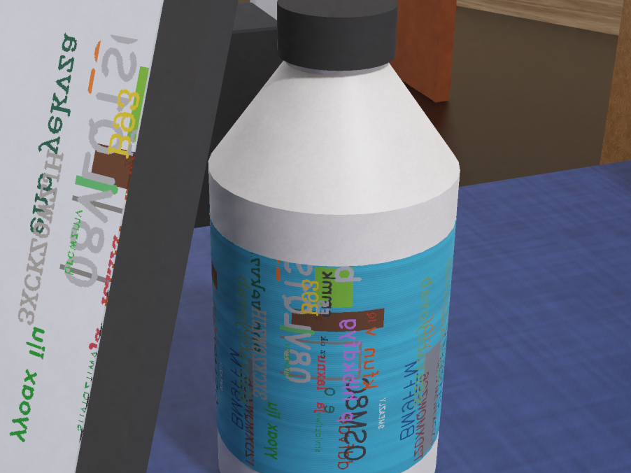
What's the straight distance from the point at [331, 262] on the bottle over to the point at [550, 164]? 2578 mm.
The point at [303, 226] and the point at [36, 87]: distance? 86 mm.
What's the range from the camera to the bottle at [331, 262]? 255 mm.
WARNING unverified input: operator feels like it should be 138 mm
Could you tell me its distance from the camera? 255 mm.
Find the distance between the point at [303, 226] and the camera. 251 mm.
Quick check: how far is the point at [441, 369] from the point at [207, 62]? 151 mm.
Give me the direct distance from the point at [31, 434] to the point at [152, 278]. 38 mm.
